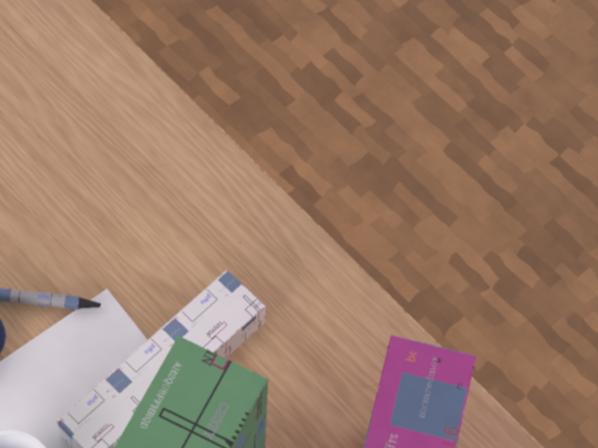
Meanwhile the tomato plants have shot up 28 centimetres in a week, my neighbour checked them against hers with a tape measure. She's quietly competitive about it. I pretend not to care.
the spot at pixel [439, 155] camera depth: 211.1 centimetres
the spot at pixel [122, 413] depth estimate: 126.3 centimetres
